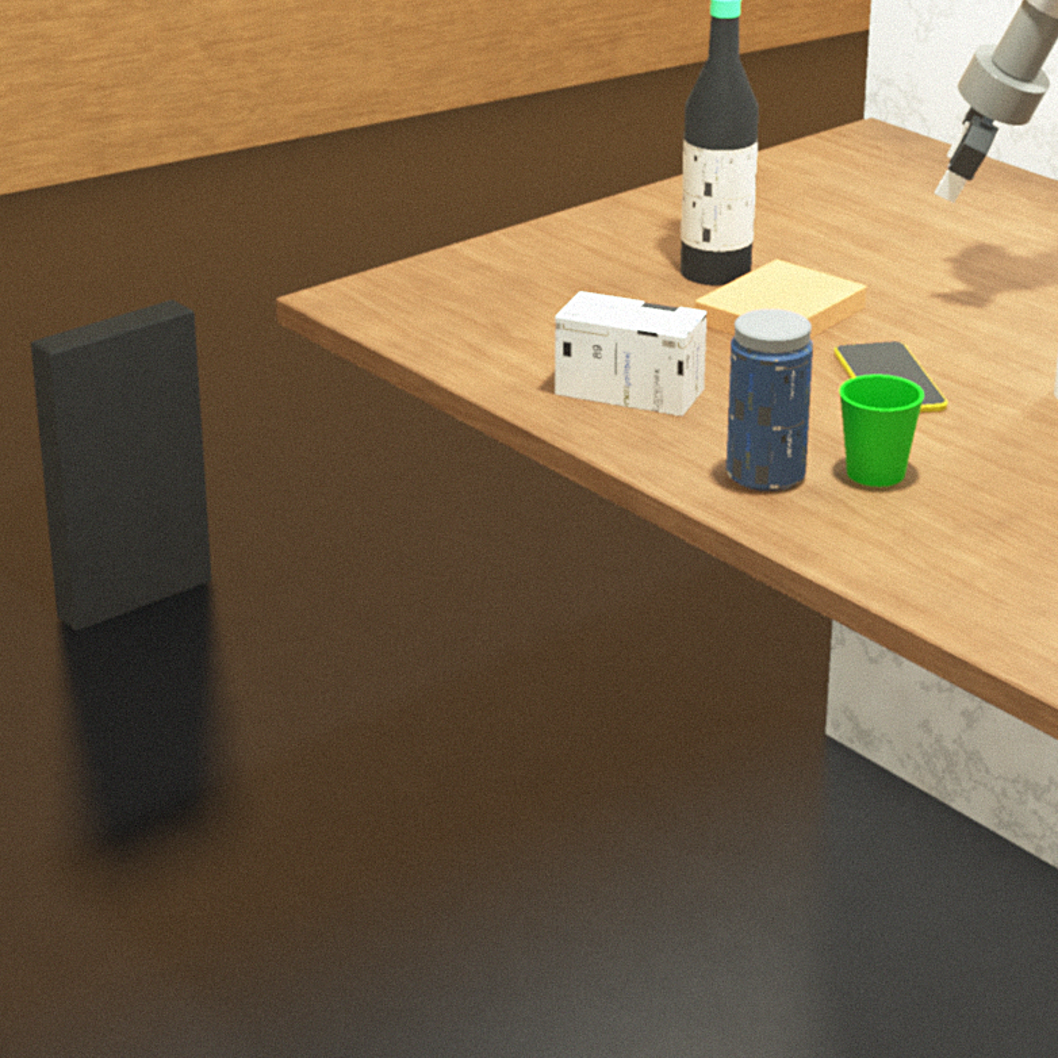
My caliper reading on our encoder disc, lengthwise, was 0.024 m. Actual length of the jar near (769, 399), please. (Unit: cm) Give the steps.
Distance: about 218.0 cm
Edges: (764, 490), (774, 308)
Span in the image = sqrt((774 - 764)^2 + (490 - 308)^2) = 182 px
Focal length: about 2490 px
Actual span = distance * span in the image / focal length = 218.0 * 182 / 2490 = 15.9 cm
